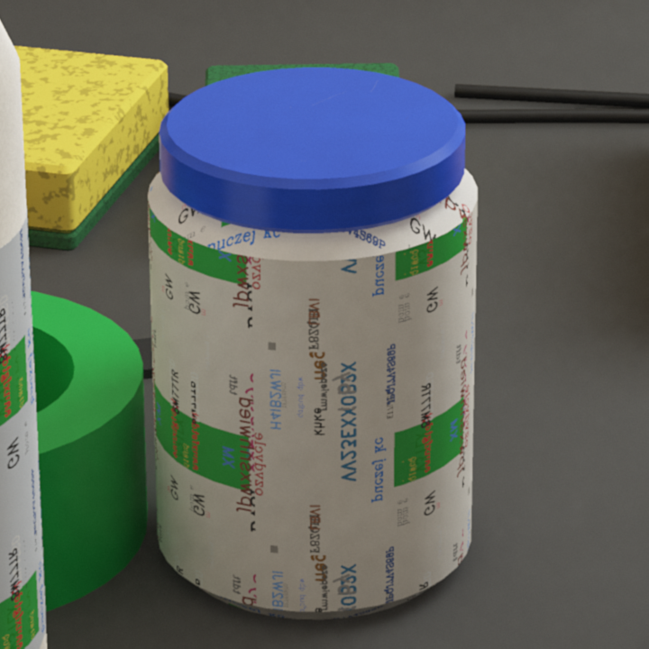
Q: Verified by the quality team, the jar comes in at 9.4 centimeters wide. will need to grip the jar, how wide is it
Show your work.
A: Real size = 9.4 cm (as stated)
So the width is 9.4 cm.
